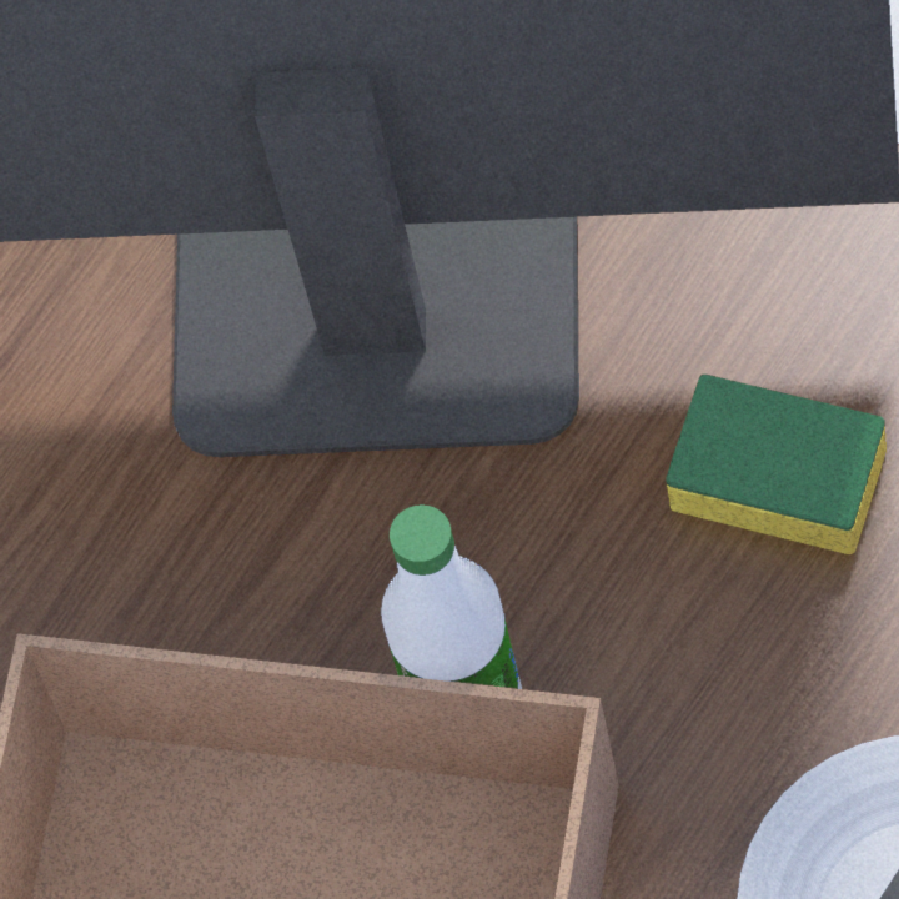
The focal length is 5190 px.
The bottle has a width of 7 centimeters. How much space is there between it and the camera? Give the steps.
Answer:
Real span = 7.0 cm (given)
Edges: (382, 618), (497, 590)
Span in pixels = sqrt((497 - 382)^2 + (618 - 590)^2) = 118 px
Depth = focal length * real span / span in pixels = 5190 * 7.0 / 118 = 307.9 cm
